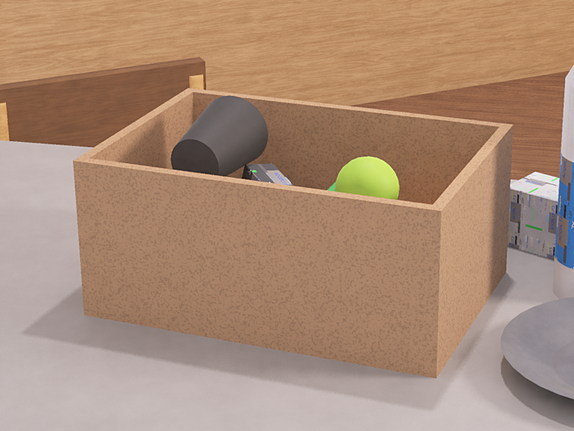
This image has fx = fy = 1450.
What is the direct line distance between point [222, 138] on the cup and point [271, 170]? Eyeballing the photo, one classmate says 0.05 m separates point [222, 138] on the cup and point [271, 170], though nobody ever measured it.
0.08 m.
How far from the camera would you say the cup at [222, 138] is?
1.48 m.
